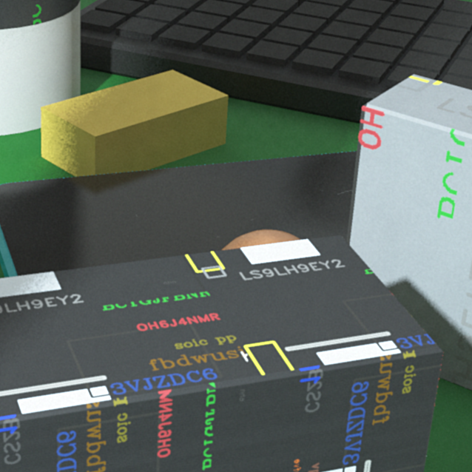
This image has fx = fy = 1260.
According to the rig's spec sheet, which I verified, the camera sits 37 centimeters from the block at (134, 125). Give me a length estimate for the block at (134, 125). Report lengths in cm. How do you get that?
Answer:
Depth ~ 37.0 cm (from the question)
Edge pixels: (41, 153), (227, 100)
Size in pixels = sqrt((227 - 41)**2 + (153 - 100)**2) = 193 px
True size = depth * size in pixels / focal length = 37.0 * 193 / 1260 = 5.7 cm
